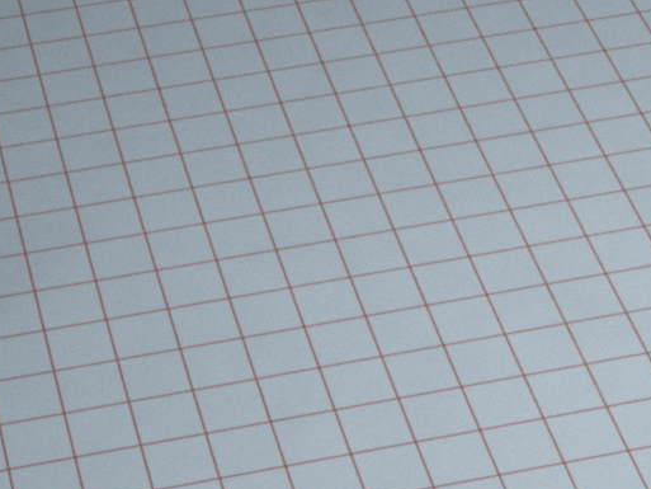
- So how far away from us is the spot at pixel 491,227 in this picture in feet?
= 6
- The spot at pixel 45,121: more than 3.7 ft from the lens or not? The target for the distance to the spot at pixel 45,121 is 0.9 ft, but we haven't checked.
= yes
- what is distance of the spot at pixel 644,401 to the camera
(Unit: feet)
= 5.5
